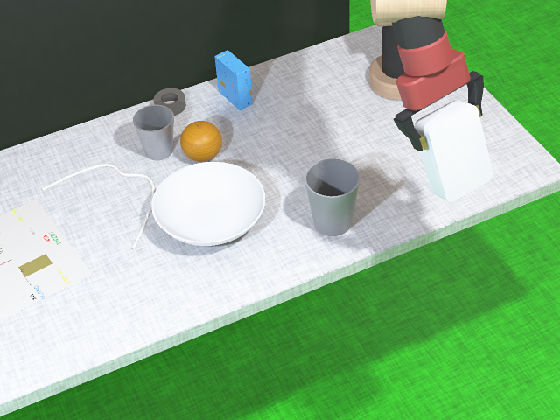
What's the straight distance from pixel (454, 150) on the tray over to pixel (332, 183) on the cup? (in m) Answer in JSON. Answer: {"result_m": 0.34}
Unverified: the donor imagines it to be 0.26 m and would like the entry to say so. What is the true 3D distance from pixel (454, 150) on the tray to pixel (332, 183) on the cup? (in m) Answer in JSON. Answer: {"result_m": 0.34}
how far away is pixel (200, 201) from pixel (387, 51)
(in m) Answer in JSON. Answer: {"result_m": 0.44}
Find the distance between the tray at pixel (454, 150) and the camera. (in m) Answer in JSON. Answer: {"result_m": 1.5}
